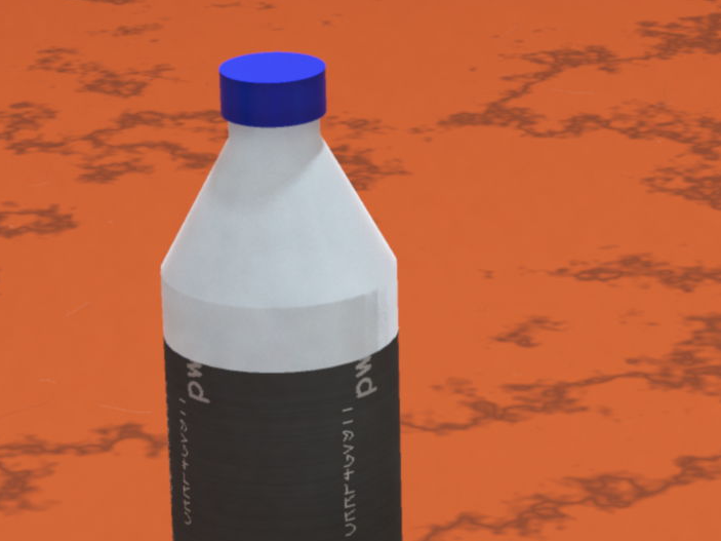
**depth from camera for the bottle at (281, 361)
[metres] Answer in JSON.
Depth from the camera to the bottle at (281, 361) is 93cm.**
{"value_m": 0.93}

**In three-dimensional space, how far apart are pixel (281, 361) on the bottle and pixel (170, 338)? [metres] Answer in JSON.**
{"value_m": 0.039}

